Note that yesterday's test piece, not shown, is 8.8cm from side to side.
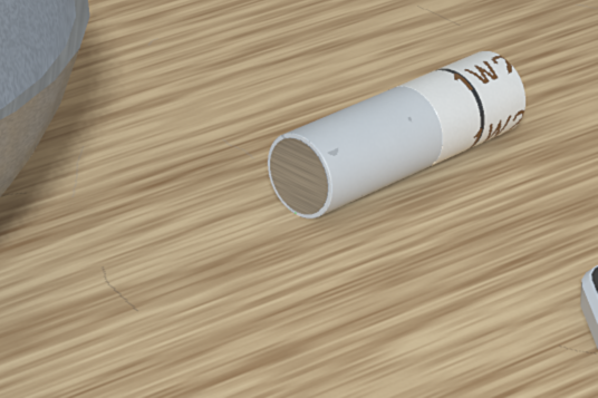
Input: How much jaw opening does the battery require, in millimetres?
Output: 21 mm
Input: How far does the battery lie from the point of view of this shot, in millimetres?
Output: 681 mm
